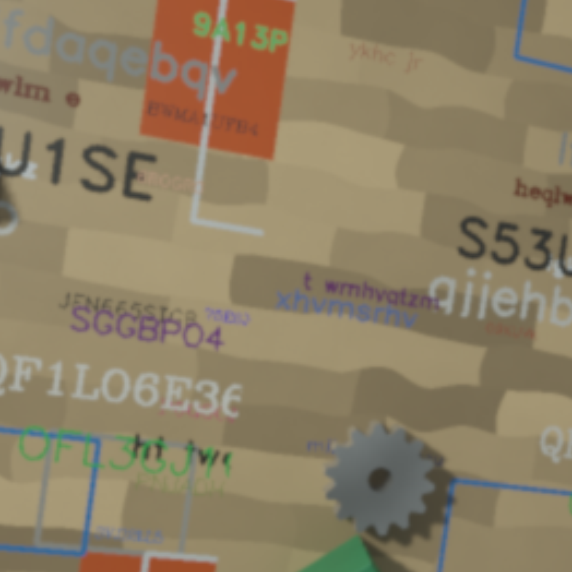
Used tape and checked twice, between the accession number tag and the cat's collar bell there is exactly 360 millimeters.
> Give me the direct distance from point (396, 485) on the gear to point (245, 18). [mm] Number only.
176
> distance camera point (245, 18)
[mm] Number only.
272
